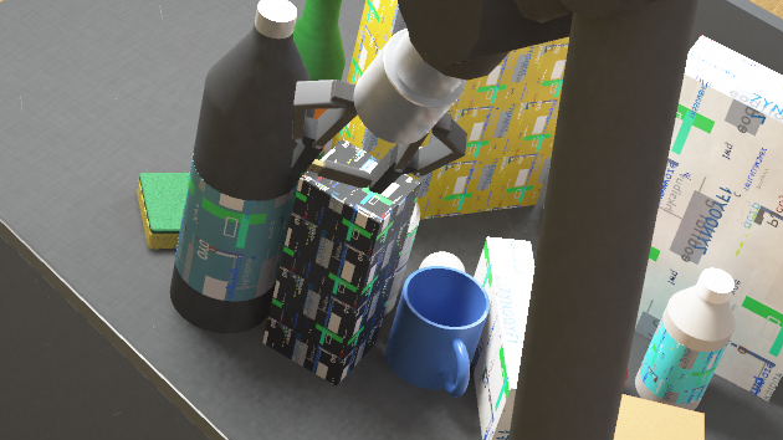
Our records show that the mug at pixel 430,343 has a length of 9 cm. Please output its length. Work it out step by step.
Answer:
True span: about 9.0 cm, as given
Answer: 9.0 cm
